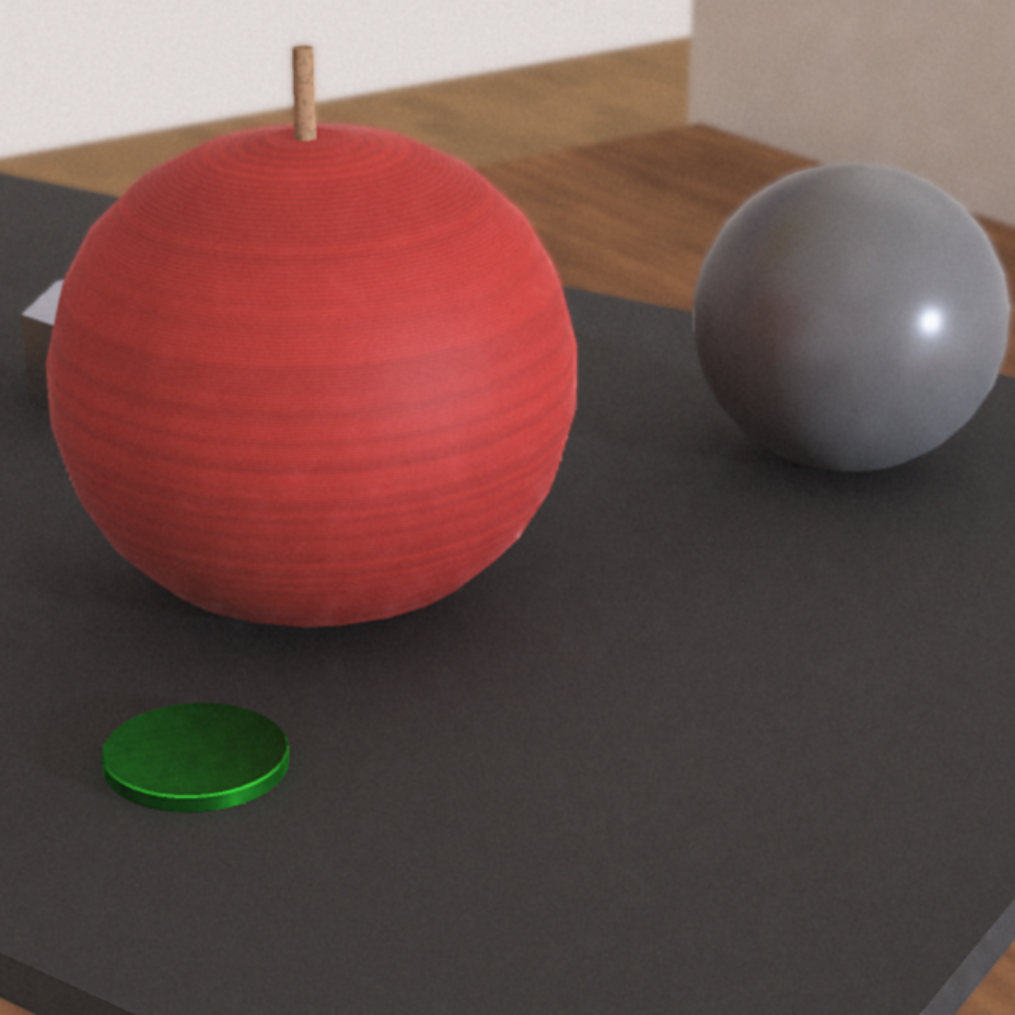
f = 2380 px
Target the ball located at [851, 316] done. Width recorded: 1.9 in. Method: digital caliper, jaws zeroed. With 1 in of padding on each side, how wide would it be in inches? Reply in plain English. It works out to 3.9 in.
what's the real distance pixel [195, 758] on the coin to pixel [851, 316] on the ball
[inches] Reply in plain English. The distance from pixel [195, 758] on the coin to pixel [851, 316] on the ball is 5 in.
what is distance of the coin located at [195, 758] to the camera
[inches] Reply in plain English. In camera coordinates, the coin located at [195, 758] has a depth of 12.1 in.
